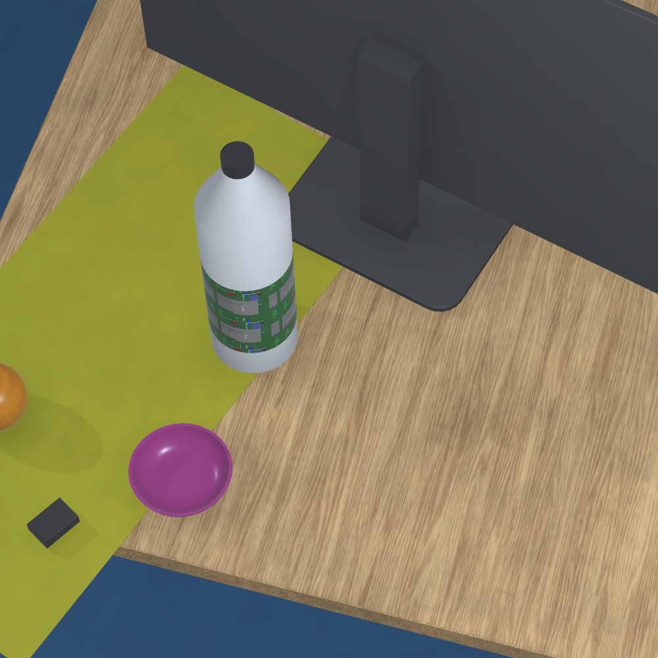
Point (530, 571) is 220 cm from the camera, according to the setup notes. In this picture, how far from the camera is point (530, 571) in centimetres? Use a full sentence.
The range from the camera to point (530, 571) is 220 cm.
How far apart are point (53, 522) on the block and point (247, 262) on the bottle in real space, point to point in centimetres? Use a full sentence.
Taking depth into account, point (53, 522) on the block and point (247, 262) on the bottle are 37 cm apart.
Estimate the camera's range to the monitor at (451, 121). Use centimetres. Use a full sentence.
The monitor at (451, 121) is at a depth of 222 cm.
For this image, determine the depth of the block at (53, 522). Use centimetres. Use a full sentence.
The distance between the lens and the block at (53, 522) is 222 cm.
